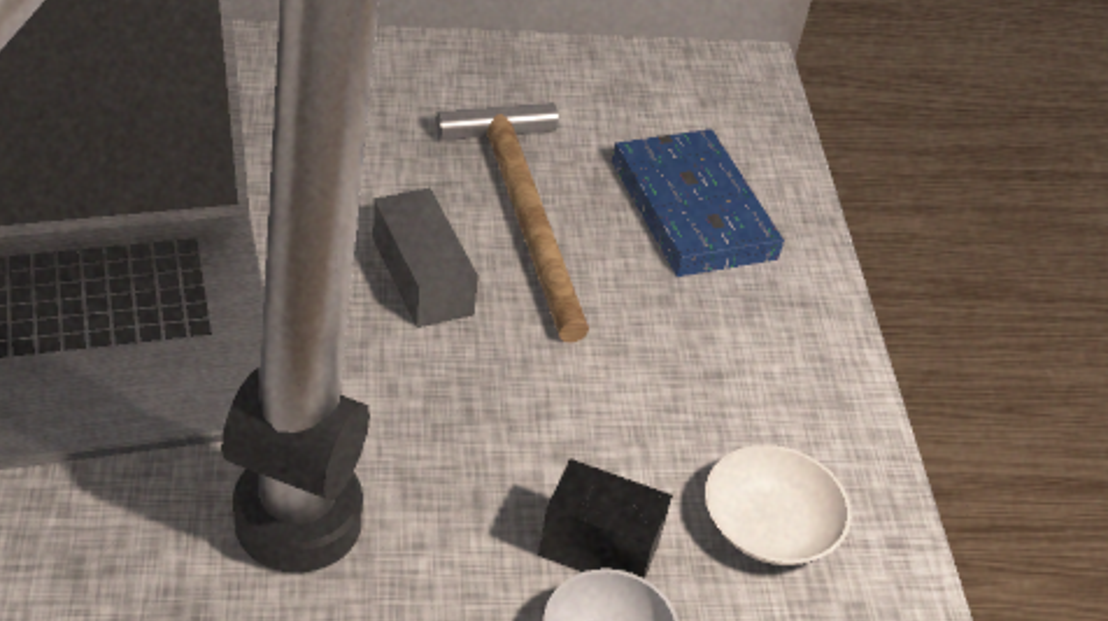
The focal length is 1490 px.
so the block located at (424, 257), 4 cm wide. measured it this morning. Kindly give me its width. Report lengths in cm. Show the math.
True size ~ 4.0 cm (your figure)
So the width is 4.0 cm.
